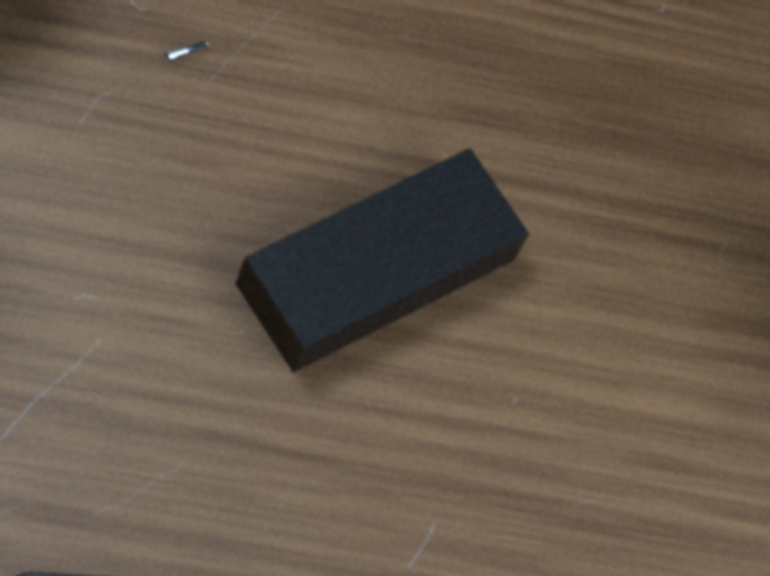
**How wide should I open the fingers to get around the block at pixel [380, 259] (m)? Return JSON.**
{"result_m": 0.047}

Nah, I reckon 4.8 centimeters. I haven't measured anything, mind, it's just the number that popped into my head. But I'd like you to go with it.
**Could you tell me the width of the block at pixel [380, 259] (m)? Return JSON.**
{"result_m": 0.047}

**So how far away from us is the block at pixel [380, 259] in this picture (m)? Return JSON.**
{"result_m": 1.006}

